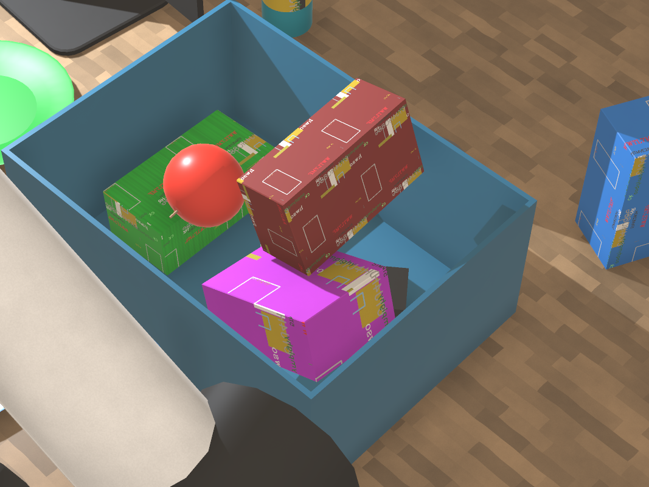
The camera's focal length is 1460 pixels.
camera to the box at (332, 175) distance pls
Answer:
around 129.6 cm
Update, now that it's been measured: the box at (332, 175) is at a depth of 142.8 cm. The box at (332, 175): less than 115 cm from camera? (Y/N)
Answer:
N
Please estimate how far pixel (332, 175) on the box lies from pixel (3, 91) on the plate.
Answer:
around 57.7 cm
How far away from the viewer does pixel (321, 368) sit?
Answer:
around 141.8 cm
